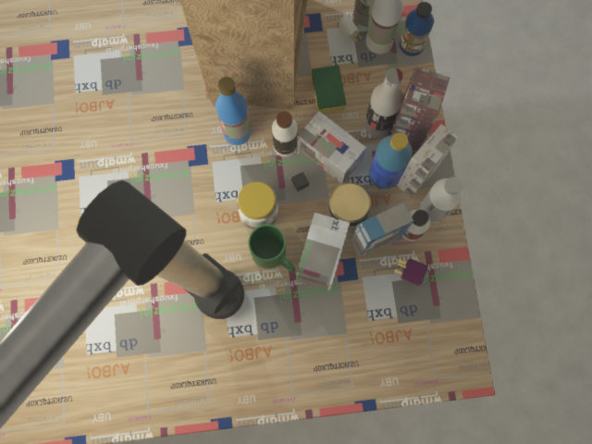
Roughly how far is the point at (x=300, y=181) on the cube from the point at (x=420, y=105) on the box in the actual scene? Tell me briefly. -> 11.5 in or so.
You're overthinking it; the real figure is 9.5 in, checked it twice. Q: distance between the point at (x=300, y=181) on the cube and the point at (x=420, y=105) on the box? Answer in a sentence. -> The answer is 9.5 in.
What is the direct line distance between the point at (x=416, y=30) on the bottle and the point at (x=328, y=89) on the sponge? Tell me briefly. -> Straight line: 6.9 in.
